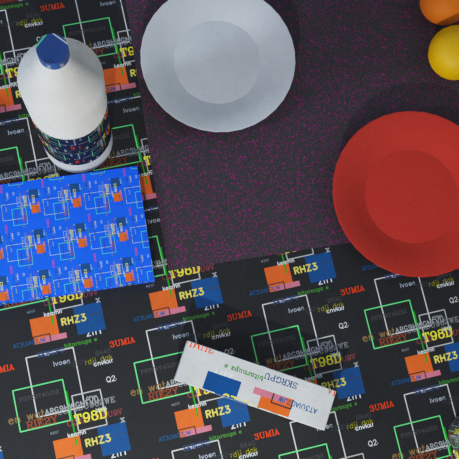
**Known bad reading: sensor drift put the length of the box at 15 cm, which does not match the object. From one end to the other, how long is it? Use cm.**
19 cm

